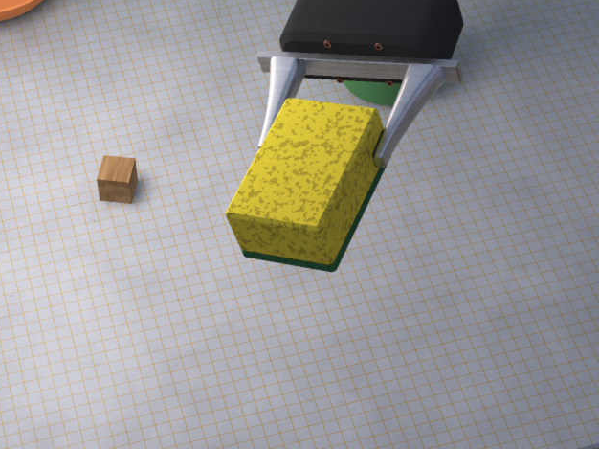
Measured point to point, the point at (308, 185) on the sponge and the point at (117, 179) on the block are 0.35 m apart.
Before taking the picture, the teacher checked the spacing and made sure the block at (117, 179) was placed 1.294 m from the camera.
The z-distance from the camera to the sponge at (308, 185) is 0.975 m.
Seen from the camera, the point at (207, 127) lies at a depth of 1.362 m.
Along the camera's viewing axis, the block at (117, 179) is 1.294 m out.
